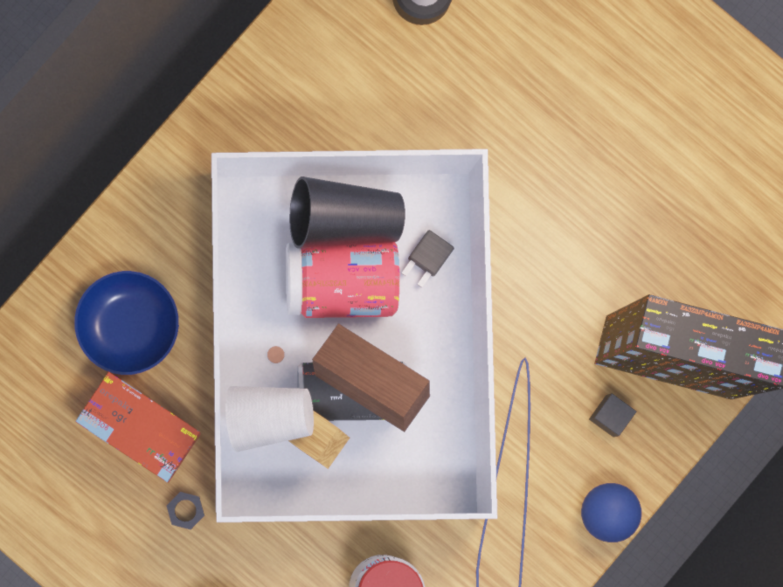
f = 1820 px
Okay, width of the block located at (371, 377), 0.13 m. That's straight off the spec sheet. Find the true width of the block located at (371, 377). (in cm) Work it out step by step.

Real span = 13.0 cm (as stated)
No estimate is needed, so the answer is 13.0 cm.
